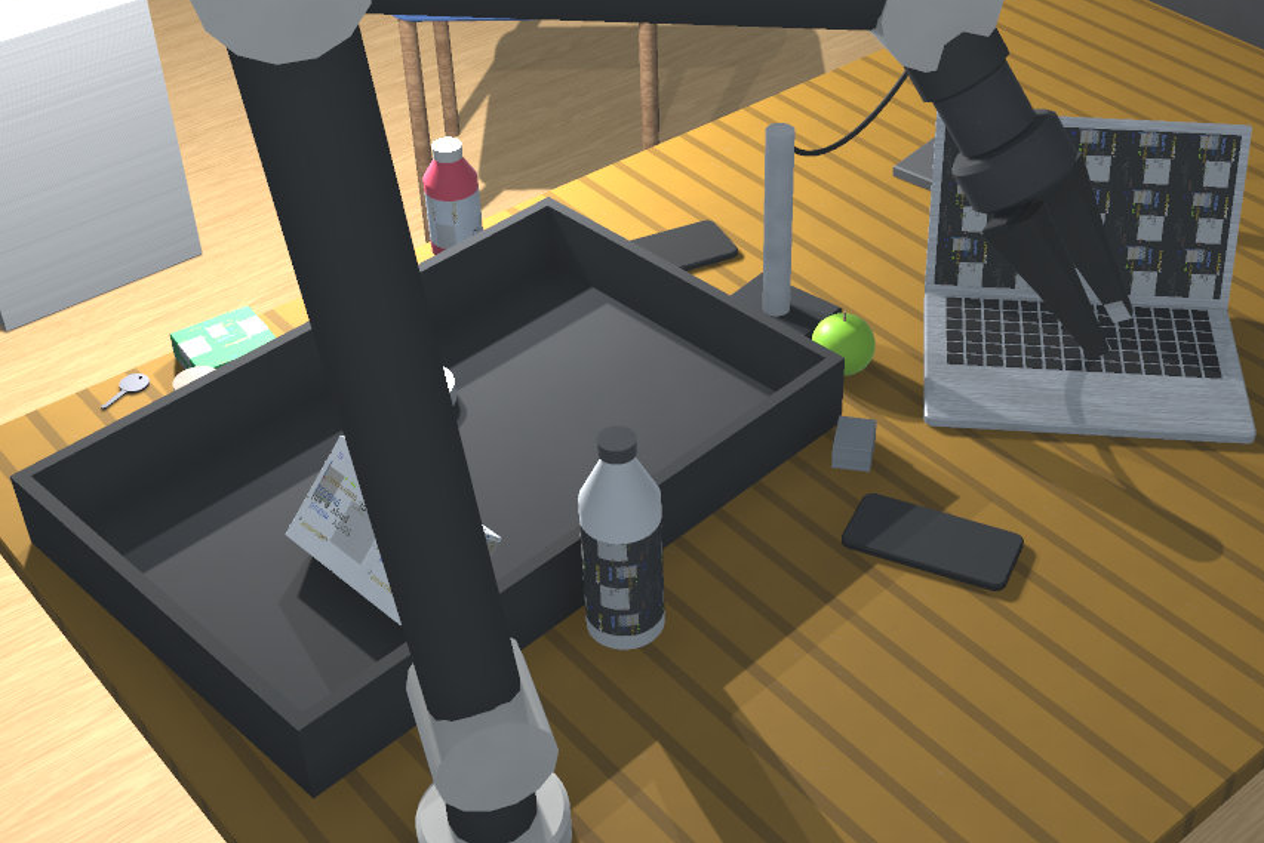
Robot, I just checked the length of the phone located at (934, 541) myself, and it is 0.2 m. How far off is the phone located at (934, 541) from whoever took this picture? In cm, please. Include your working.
True span = 20.0 cm, as given
Endpoints: (852, 518), (1013, 564)
Apparent span = sqrt((1013 - 852)^2 + (564 - 518)^2) = 167 px
Focal length ≈ 1750 px
Distance from the camera = focal length * true span / apparent span = 1750 * 20.0 / 167 = 209.6 cm
